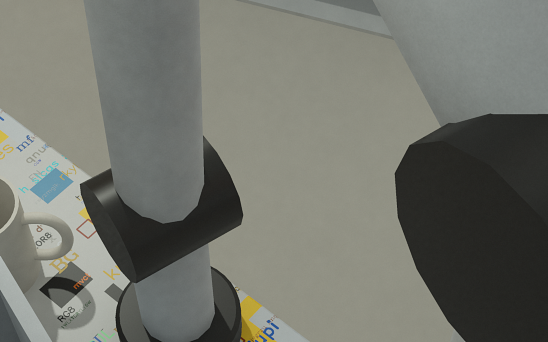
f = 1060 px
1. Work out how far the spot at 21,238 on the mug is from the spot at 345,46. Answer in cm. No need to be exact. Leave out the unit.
134
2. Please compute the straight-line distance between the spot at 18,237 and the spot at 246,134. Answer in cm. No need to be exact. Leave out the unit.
115
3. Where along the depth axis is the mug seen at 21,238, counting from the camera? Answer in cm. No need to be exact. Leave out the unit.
87
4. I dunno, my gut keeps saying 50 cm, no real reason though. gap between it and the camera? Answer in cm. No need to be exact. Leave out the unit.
87
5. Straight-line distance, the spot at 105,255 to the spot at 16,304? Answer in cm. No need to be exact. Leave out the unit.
17
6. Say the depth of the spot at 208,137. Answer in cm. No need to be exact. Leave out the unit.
199
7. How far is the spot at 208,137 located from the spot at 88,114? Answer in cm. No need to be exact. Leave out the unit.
23
